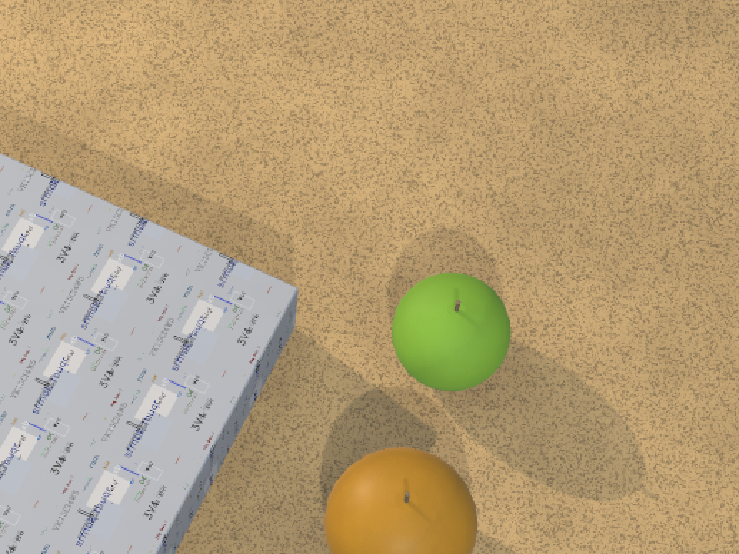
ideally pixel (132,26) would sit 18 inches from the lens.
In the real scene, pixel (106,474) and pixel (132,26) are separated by 12 inches, point to point.
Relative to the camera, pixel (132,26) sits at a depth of 54 inches.
